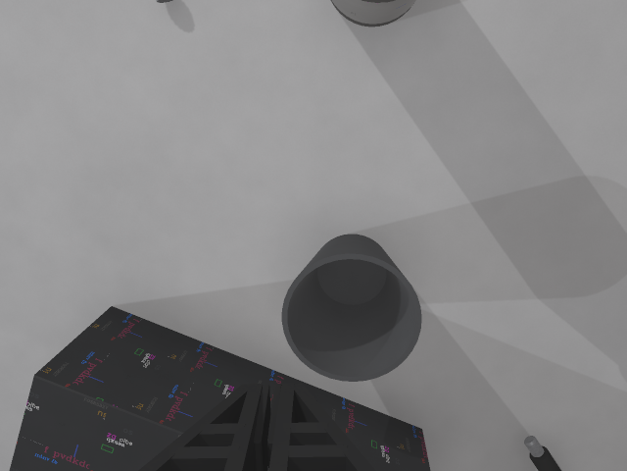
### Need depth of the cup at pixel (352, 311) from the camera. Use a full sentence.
Measured from the camera, the cup at pixel (352, 311) is 338 millimetres away.

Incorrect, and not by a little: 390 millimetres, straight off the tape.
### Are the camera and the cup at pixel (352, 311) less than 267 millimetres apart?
no

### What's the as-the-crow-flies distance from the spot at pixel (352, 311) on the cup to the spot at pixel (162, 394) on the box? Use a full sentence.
A string stretched from the spot at pixel (352, 311) on the cup to the spot at pixel (162, 394) on the box would measure 149 millimetres.

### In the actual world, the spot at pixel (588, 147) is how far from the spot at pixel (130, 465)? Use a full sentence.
Going straight from the spot at pixel (588, 147) to the spot at pixel (130, 465) covers 379 millimetres.

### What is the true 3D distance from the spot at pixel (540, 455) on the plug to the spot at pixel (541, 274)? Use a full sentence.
In the real scene, the spot at pixel (540, 455) on the plug and the spot at pixel (541, 274) are separated by 153 millimetres, point to point.

